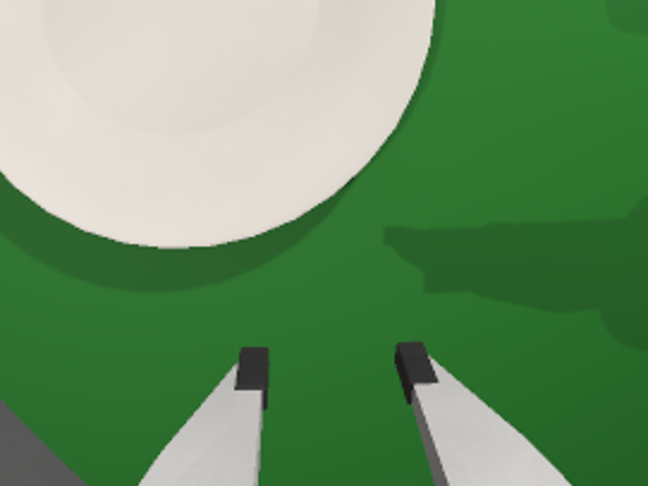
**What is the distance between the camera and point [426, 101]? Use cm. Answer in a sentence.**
Point [426, 101] sits 26.5 centimetres from the camera.

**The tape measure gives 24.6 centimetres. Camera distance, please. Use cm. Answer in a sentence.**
The depth of point [426, 101] is 24.6 centimetres.

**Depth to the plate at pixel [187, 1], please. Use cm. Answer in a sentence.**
The camera is separated from the plate at pixel [187, 1] by 22 centimetres.

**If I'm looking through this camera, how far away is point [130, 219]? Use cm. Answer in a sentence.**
Along the camera's viewing axis, point [130, 219] is 23.3 centimetres out.

